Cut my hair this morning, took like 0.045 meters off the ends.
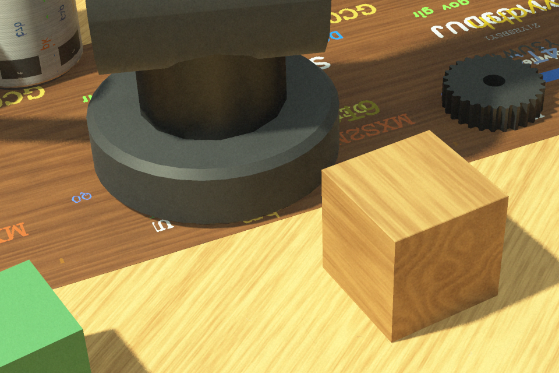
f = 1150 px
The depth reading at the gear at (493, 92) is 0.637 meters.
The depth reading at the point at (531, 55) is 0.697 meters.
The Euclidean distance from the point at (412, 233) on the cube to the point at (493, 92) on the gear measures 0.186 meters.
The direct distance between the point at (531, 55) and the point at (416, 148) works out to 0.204 meters.
